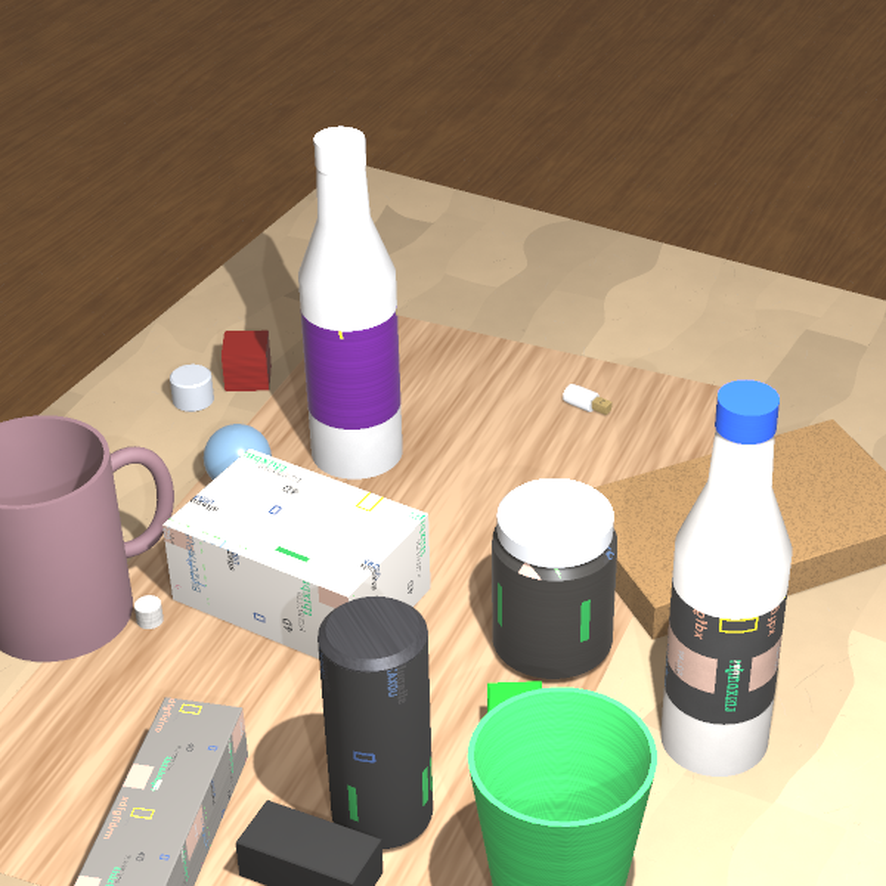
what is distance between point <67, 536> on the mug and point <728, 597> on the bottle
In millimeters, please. 367 mm
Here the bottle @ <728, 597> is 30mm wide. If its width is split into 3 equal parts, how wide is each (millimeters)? It works out to 10 mm.
